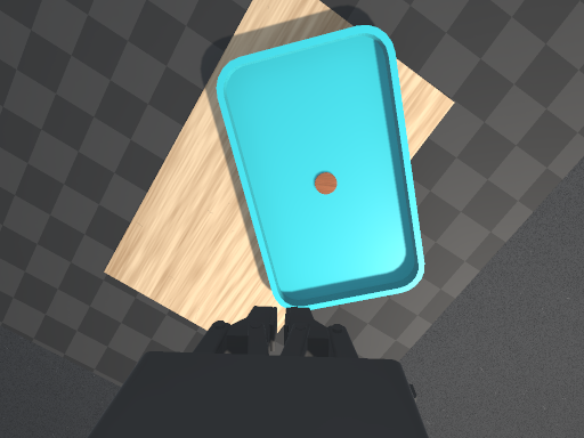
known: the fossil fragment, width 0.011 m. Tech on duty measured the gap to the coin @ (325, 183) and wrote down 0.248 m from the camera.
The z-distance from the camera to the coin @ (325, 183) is 0.248 m.
